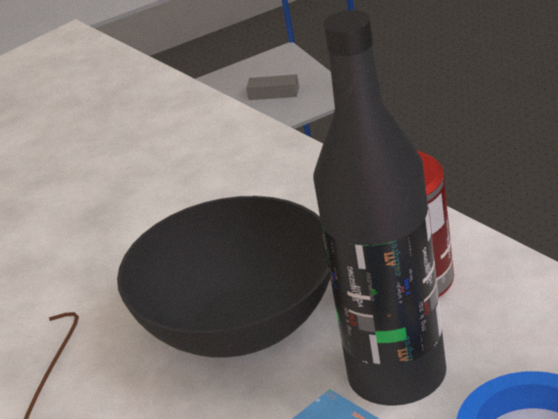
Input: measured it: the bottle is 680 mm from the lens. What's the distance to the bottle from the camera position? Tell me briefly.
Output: From what you told me, 680 mm.
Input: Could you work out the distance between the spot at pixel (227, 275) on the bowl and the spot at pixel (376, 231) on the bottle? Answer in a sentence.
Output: I get 200 mm.
